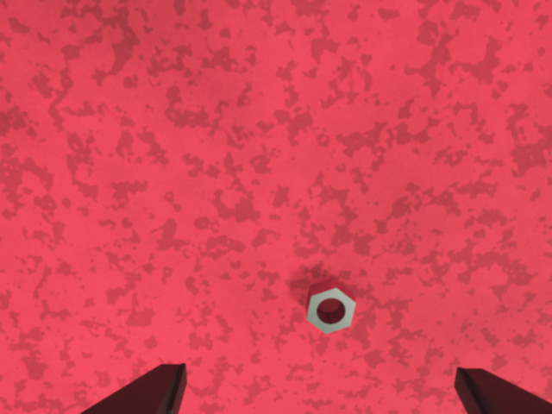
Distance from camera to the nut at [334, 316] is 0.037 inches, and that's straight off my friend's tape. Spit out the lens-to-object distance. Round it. That 0.037 inches doesn't fit this picture. I'd estimate 7 inches.
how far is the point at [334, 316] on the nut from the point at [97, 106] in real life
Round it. They're about 4 inches apart.
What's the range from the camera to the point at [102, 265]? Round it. 7 inches or so.
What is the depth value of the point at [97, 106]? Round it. About 6 inches from the camera.
